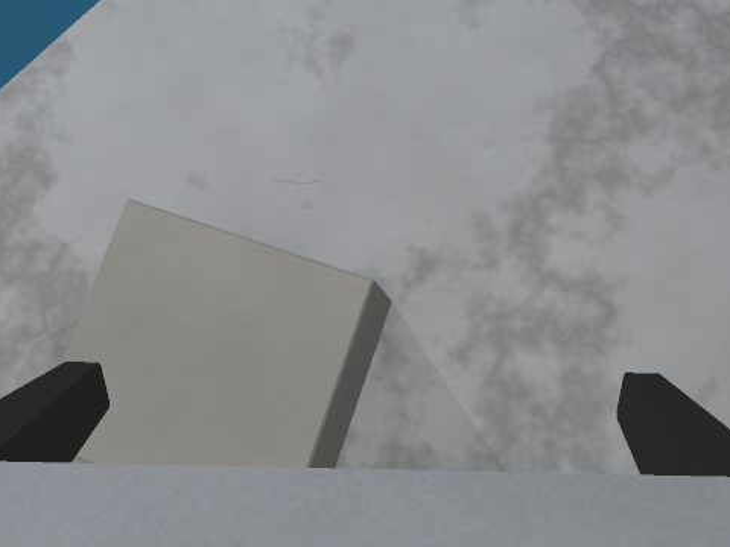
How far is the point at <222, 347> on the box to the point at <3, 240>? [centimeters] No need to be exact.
16 cm
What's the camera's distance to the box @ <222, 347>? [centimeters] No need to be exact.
17 cm
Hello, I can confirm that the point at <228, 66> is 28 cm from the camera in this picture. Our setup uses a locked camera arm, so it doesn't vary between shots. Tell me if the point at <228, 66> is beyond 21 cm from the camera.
yes
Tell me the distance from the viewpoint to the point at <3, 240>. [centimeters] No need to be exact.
28 cm
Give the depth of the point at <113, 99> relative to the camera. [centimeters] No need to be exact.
28 cm
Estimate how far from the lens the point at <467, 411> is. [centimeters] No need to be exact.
25 cm
